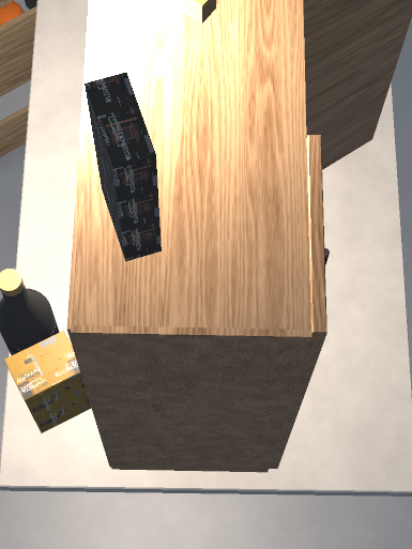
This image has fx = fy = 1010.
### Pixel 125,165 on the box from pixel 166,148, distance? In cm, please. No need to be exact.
About 22 cm.

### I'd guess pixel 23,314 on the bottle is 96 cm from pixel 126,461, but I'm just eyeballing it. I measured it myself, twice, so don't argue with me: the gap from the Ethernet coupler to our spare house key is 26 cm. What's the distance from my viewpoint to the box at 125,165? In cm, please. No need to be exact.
About 82 cm.

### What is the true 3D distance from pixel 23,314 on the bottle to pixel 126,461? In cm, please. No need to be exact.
About 27 cm.

